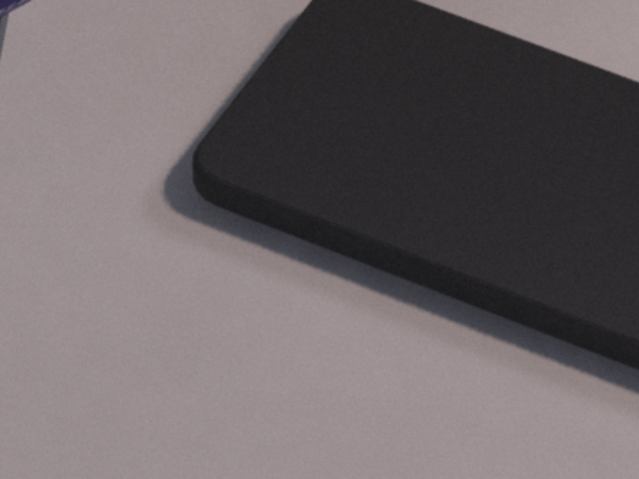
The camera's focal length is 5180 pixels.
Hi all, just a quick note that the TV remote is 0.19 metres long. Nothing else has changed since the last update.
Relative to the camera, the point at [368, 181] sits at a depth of 1.14 metres.
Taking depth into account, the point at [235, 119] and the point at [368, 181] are 0.04 metres apart.
